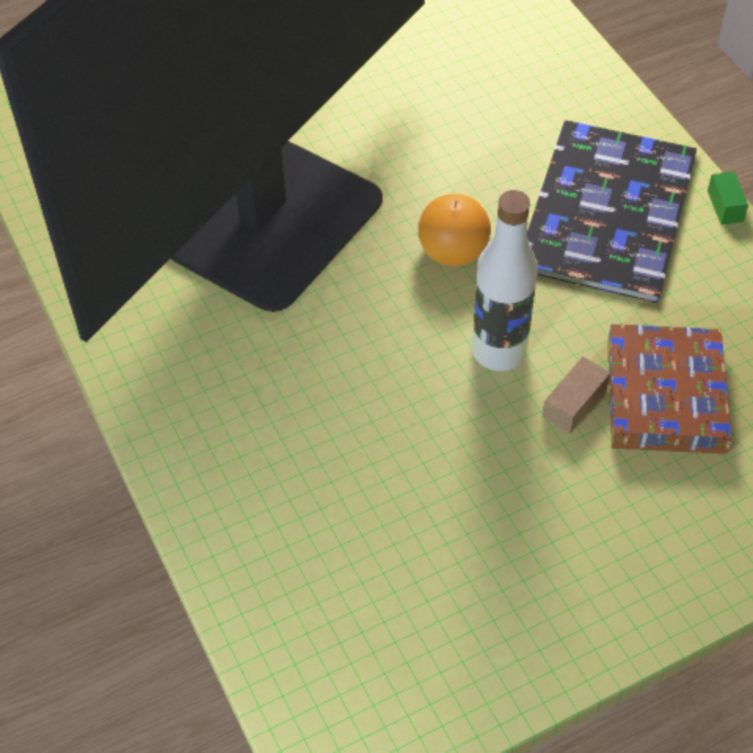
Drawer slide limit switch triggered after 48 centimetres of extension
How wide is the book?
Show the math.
Distance ≈ 161.9 cm
Edge pixels: (540, 192), (677, 226)
Span in pixels = √((677 − 540)² + (226 − 192)²) = 141 px
Focal length ≈ 1410 px
Physical span = distance × span in pixels / focal length = 161.9 × 141 / 1410 = 16.2 cm
